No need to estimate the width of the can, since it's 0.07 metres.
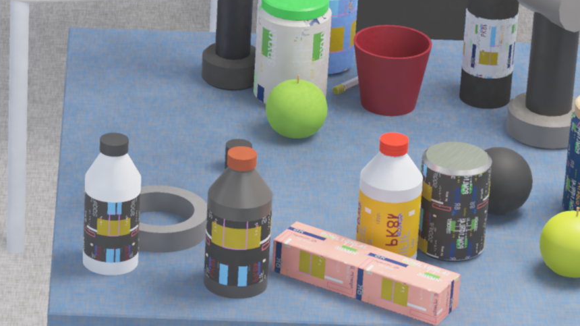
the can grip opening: 0.07 metres.
